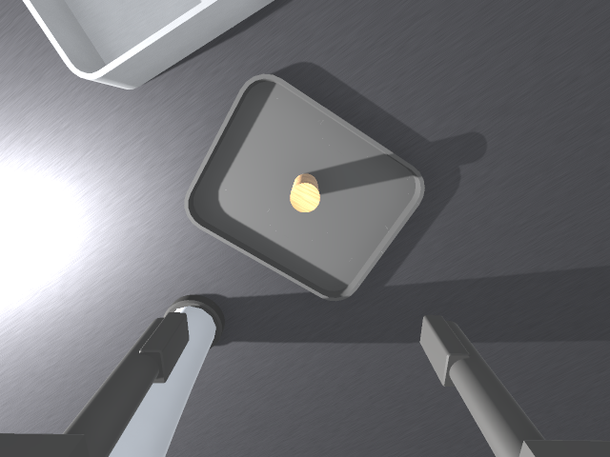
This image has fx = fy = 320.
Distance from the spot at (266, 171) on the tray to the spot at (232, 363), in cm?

31.6 centimeters.

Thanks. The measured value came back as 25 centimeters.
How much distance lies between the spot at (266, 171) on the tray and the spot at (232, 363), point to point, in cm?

25 centimeters.

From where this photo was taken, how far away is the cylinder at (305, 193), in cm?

28.1 centimeters.

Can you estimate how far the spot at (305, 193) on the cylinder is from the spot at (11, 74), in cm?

32.2 centimeters.

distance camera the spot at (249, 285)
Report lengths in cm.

38.7 centimeters.

